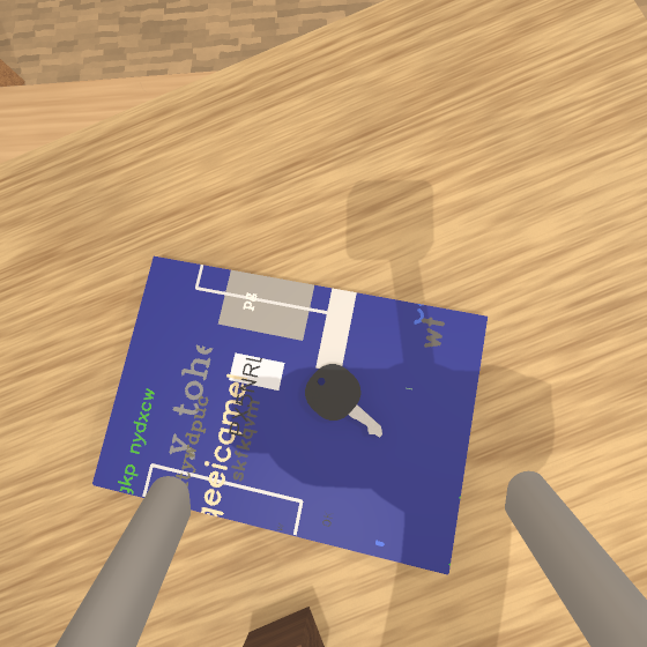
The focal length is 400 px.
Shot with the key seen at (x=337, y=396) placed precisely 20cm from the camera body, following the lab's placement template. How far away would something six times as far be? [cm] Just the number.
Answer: 120
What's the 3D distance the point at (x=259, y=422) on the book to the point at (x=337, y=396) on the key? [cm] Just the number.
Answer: 4.2
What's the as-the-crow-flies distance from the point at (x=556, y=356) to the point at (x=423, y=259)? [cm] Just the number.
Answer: 8.5
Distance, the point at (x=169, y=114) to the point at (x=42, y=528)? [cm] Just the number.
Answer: 24.7
